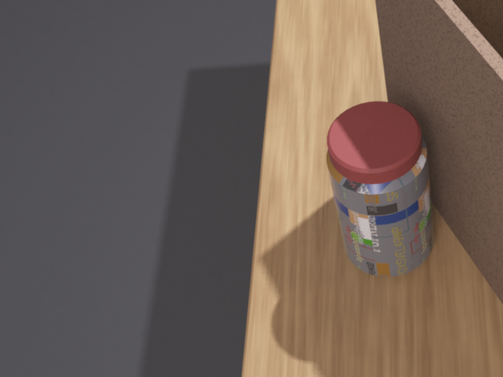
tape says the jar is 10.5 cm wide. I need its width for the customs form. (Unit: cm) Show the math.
Real span = 10.5 cm (as stated)
There's nothing to calculate: the width is 10.5 cm.
